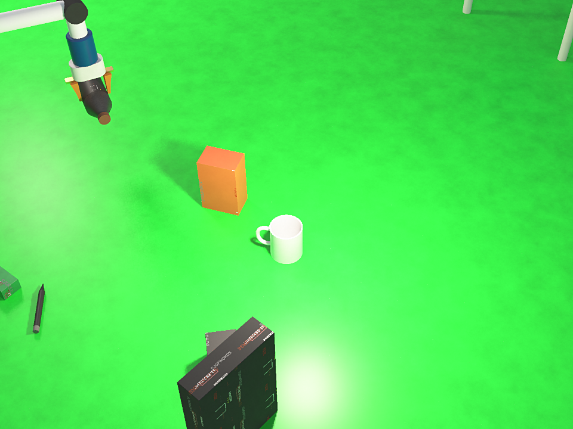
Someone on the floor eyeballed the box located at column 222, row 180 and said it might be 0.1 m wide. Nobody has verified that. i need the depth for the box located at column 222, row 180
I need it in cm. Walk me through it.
Real span ≈ 11.7 cm
Opposite edges: (199, 182), (245, 178)
Span in the image = √((245 − 199)² + (182 − 178)²) = 46 px
Focal length ≈ 780 px
Depth = focal length × real span / span in the image = 780 × 11.7 / 46 = 198.4 cm
